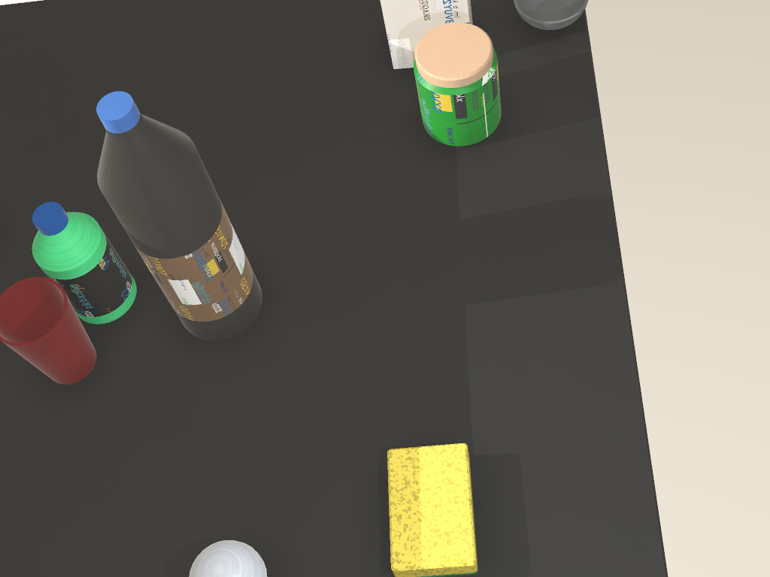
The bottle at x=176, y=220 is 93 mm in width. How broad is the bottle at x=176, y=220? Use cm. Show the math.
True size = 9.3 cm, as given
Answer: 9.3 cm
